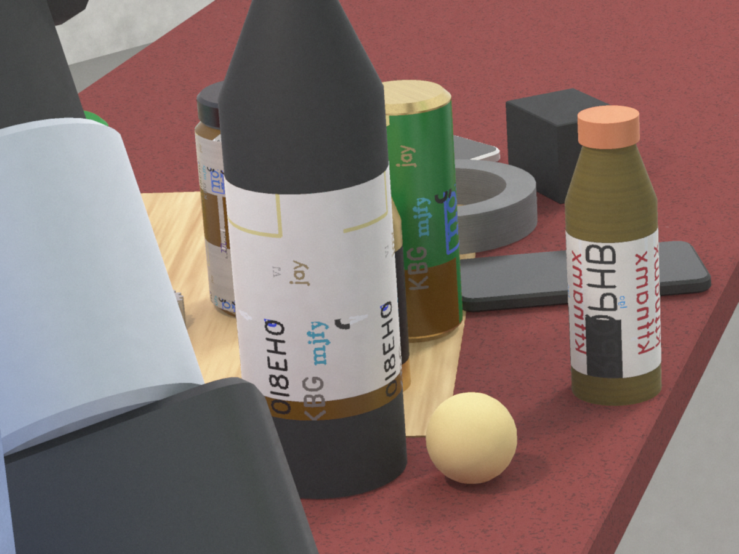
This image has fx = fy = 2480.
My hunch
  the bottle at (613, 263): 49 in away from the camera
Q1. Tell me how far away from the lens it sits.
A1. Roughly 47.7 in.

